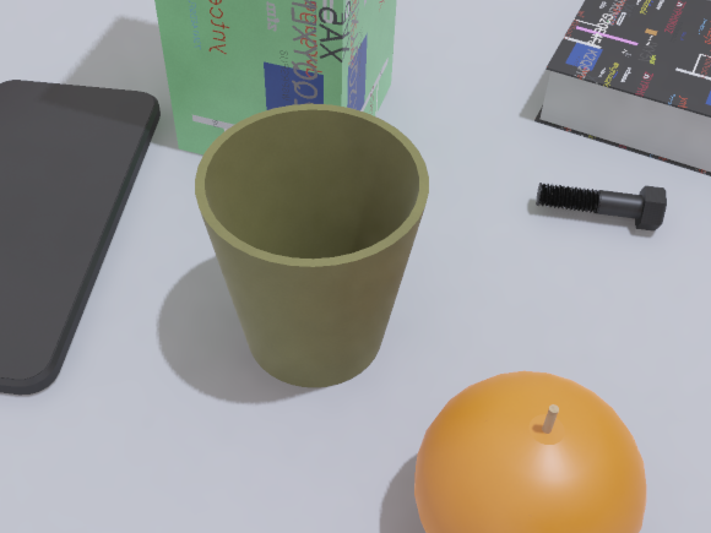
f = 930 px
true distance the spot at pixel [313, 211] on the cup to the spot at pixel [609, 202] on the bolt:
12 centimeters
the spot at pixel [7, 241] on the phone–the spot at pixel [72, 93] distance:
9 centimeters
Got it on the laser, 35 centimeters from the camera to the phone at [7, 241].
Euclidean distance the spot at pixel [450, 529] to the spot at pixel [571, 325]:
12 centimeters
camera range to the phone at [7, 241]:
35 centimeters
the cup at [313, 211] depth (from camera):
33 centimeters
